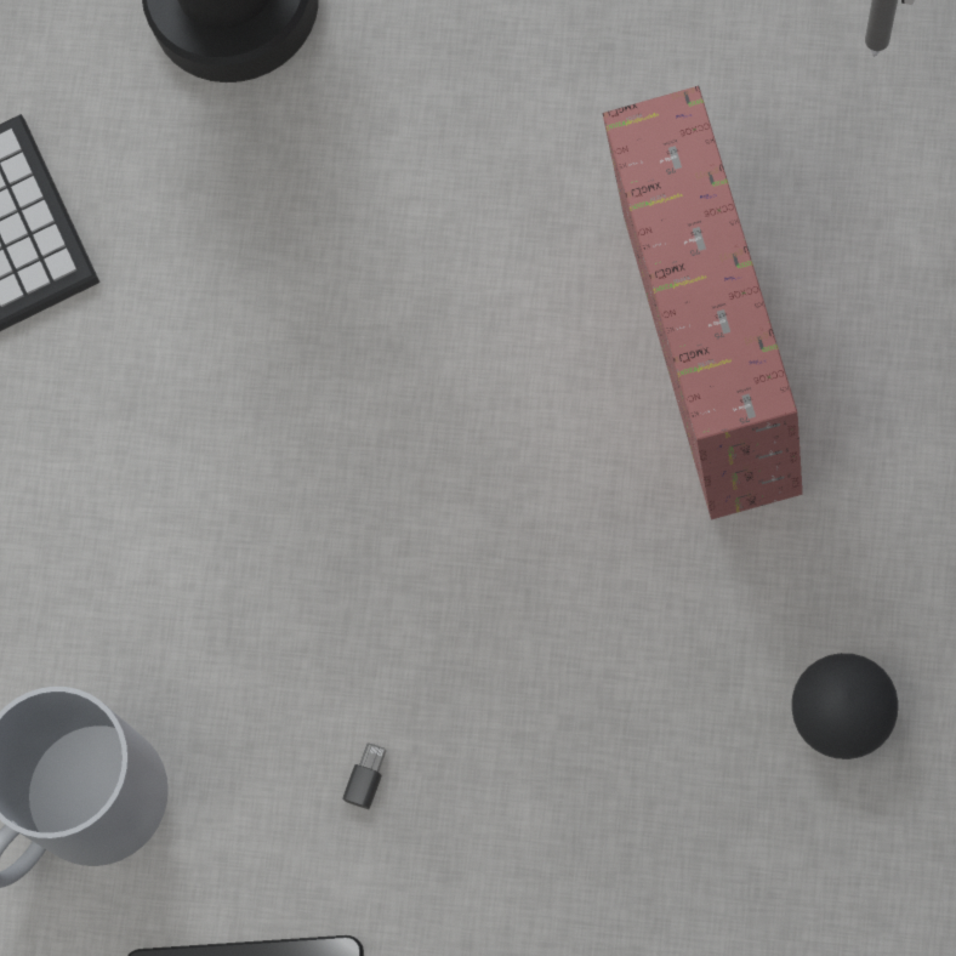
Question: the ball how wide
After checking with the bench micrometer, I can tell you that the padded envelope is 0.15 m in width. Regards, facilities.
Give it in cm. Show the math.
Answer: Distance from the camera ~ 168.3 cm
Endpoints: (793, 702), (897, 710)
Size in the image = sqrt((897 - 793)**2 + (710 - 702)**2) = 104 px
Focal length ~ 2880 px
Physical size = distance from the camera * size in the image / focal length = 168.3 * 104 / 2880 = 6.1 cm
